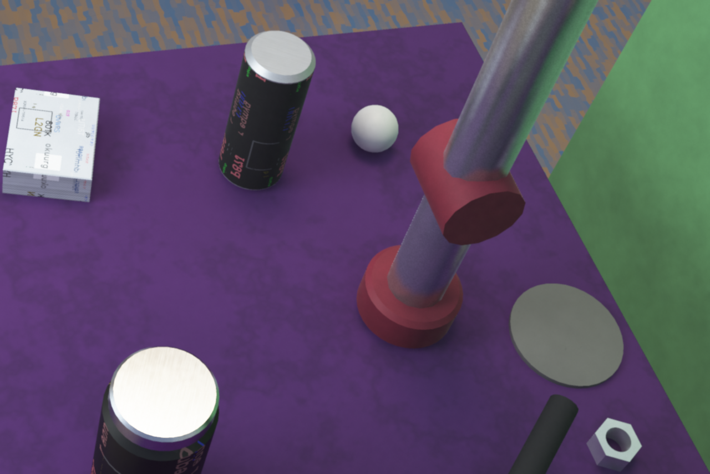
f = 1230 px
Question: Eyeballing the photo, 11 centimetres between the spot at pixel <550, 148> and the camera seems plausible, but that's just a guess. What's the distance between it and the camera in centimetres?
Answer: 207.3

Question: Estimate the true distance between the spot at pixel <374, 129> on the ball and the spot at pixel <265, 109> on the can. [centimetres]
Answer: 13.5

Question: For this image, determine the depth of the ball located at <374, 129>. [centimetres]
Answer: 101.5

